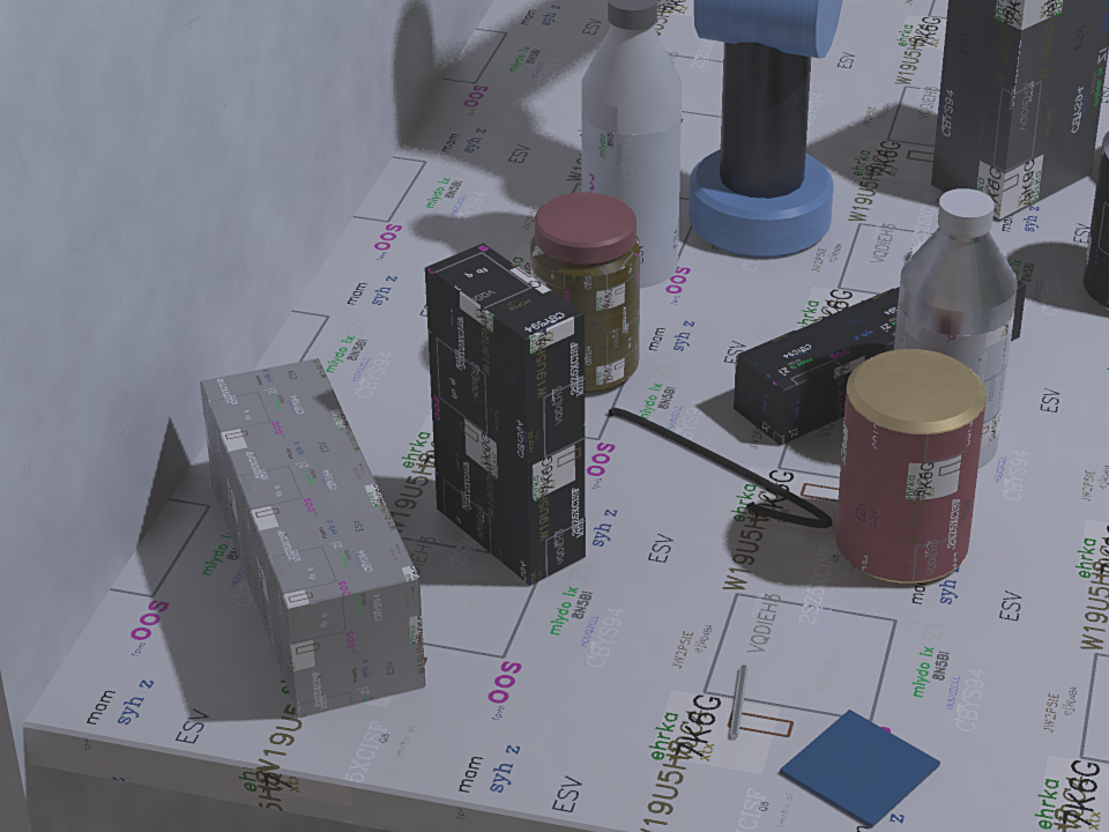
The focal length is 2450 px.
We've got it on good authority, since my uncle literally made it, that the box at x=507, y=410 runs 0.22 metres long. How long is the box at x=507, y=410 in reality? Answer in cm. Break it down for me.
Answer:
Physical size: about 22.0 cm, as given
So the length is 22.0 cm.
